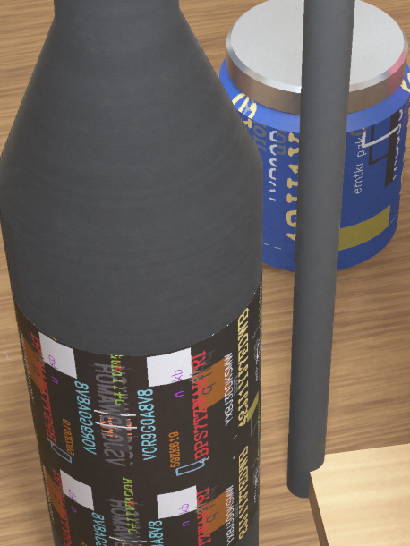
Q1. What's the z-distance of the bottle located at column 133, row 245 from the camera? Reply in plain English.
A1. It's 13.1 in away.

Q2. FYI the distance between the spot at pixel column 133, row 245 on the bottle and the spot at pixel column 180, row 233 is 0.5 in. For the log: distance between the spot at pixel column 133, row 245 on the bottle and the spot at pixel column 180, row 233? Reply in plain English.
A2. Straight line: 0.5 in.

